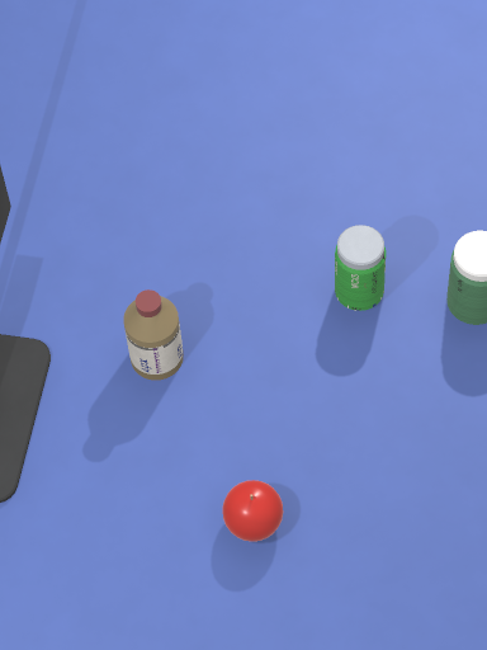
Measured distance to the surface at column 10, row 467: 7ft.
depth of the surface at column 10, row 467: 7ft.
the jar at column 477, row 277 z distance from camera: 7ft.
